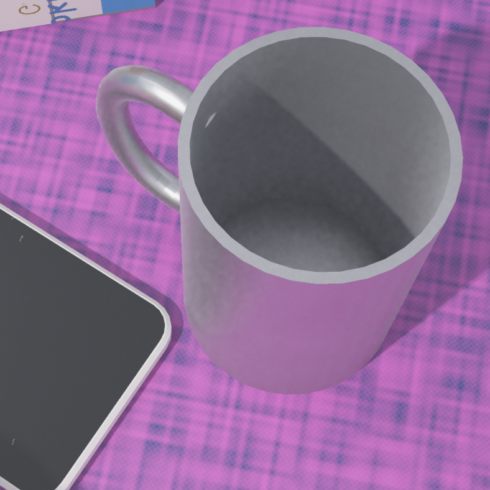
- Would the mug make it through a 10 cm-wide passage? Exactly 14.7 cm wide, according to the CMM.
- Nope.
